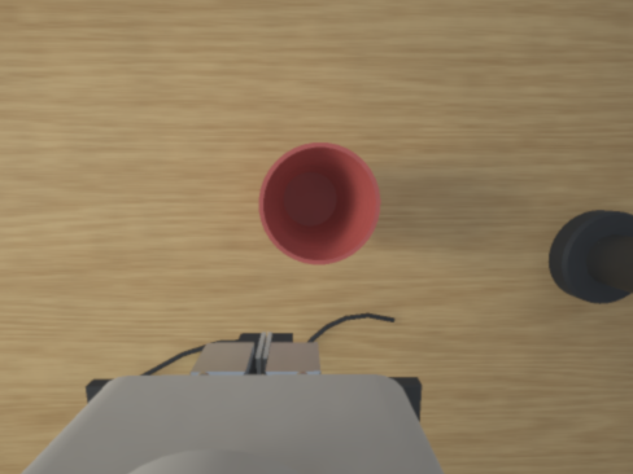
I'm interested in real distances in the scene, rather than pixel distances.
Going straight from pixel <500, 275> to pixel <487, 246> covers 33 mm.
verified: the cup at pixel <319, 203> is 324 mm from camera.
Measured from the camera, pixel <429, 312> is 354 mm away.
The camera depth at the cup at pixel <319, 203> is 324 mm.
